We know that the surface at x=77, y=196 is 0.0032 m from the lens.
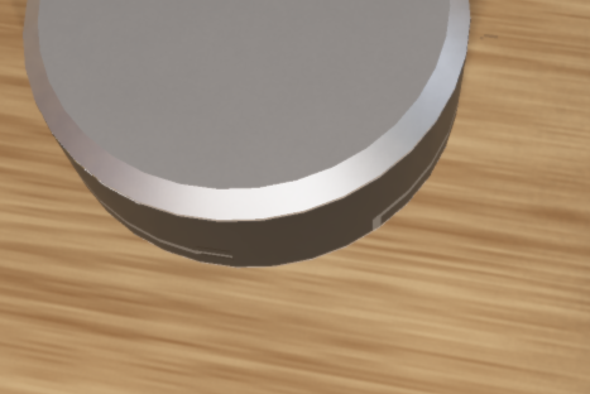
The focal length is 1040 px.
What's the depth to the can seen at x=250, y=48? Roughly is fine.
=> About 0.19 m.
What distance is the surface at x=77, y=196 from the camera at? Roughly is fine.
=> 0.0032 m can't be right. It looks like about 0.22 m.
